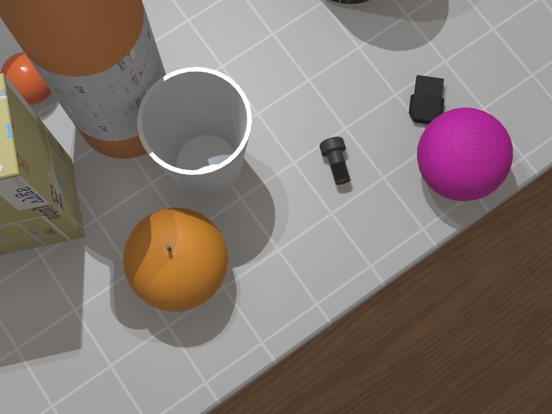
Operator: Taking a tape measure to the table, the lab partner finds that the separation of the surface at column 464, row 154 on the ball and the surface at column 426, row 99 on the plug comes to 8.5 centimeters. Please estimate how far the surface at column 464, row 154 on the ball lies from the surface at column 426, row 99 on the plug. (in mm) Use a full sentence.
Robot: Measured point to point, the surface at column 464, row 154 on the ball and the surface at column 426, row 99 on the plug are 85 mm apart.
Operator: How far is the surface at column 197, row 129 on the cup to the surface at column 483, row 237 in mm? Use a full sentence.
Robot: The Euclidean distance from the surface at column 197, row 129 on the cup to the surface at column 483, row 237 measures 879 mm.
